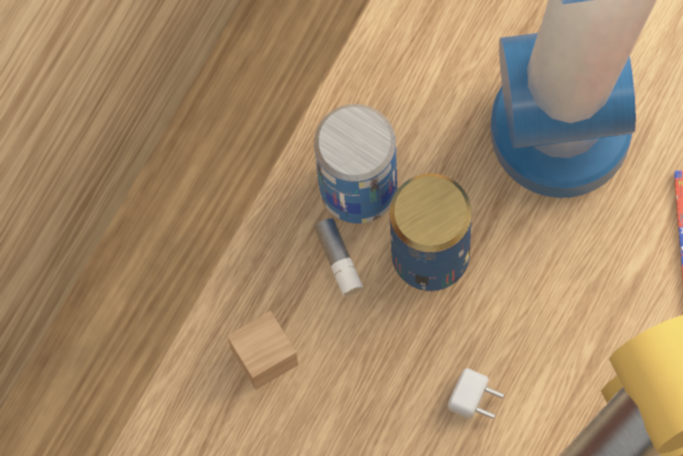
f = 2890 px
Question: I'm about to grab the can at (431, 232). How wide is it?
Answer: 0.06 metres

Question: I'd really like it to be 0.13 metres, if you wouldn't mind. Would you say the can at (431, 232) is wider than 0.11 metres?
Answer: no

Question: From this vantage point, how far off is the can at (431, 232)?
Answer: 2.31 metres

